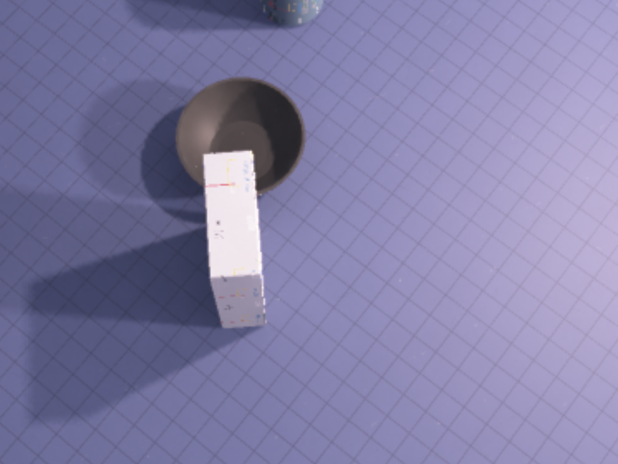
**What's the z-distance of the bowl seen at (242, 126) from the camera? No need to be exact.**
106 cm

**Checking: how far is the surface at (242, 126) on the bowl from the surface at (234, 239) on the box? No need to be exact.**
23 cm

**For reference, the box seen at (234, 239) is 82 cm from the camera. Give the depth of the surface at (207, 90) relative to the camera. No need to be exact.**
99 cm

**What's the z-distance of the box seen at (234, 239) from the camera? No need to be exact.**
82 cm

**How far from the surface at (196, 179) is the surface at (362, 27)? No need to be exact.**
23 cm

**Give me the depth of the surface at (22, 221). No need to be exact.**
100 cm

